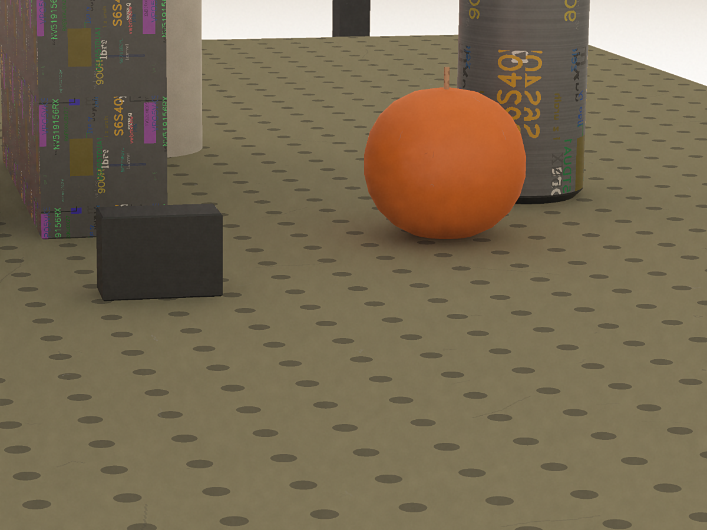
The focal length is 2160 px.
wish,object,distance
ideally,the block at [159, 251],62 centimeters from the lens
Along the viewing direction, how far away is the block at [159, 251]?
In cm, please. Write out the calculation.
True size ≈ 5.1 cm
Edges: (96, 254), (222, 250)
Apparent size = sqrt((222 - 96)^2 + (254 - 250)^2) = 126 px
Depth = focal length * true size / apparent size = 2160 * 5.1 / 126 = 87.4 cm
